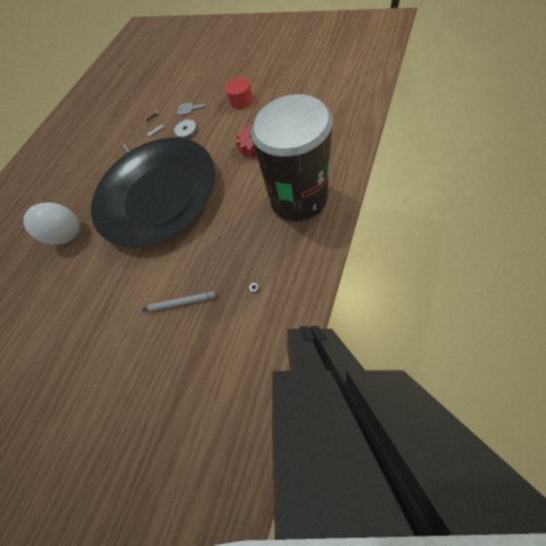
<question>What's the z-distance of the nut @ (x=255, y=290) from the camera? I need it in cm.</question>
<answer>Around 27.2 cm.</answer>
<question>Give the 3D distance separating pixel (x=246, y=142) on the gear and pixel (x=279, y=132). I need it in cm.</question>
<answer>That's roughly 15.3 cm.</answer>
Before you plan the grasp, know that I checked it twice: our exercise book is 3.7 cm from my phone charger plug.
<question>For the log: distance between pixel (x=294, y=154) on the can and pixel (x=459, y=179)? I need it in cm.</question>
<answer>I get 109 cm.</answer>
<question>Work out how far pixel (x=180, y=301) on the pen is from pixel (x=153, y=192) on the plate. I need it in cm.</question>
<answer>Around 18.5 cm.</answer>
